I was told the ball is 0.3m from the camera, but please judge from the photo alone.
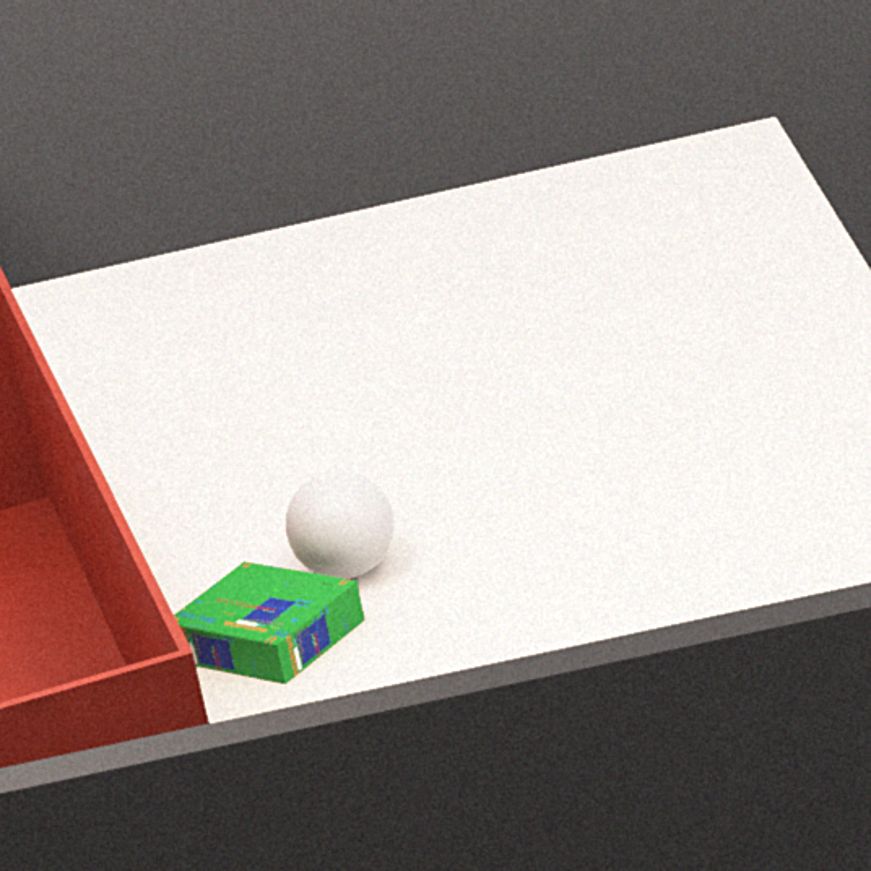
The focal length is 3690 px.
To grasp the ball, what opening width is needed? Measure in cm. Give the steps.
Depth ≈ 222.9 cm
Endpoints: (285, 524), (394, 524)
Size in the image = 394 - 285 = 109 px
Real size = depth · size in the image / focal length = 222.9 · 109 / 3690 = 6.6 cm
